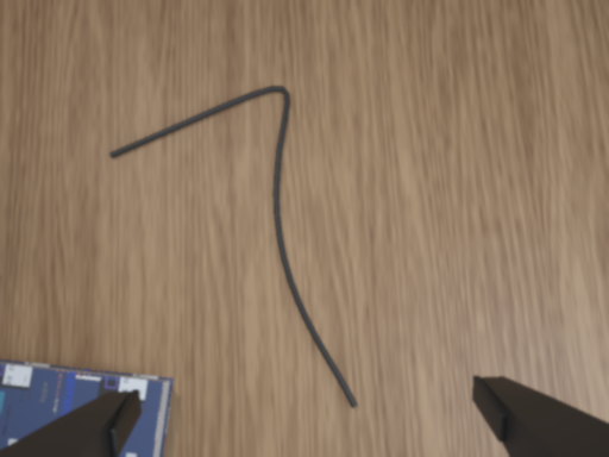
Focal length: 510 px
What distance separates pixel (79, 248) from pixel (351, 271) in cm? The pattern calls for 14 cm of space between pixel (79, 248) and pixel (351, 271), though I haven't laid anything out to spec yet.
19
